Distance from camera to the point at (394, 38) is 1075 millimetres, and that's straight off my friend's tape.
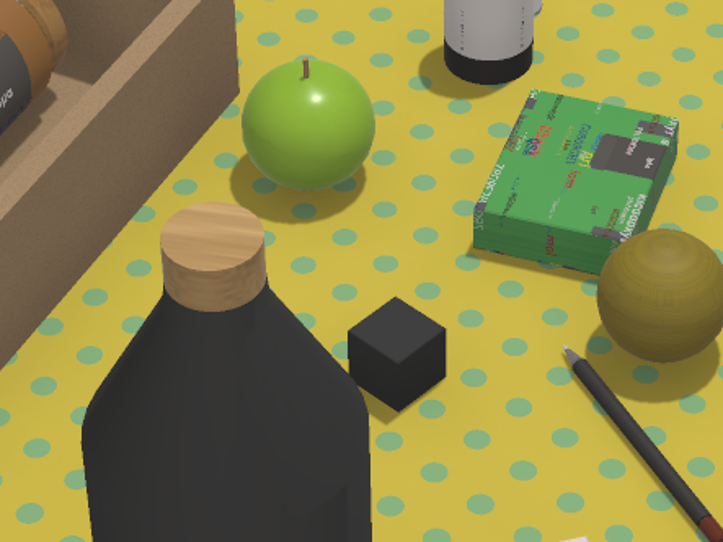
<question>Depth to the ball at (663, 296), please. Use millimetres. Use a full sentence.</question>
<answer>The distance between the lens and the ball at (663, 296) is 915 millimetres.</answer>
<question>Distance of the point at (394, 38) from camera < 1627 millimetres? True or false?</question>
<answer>true</answer>
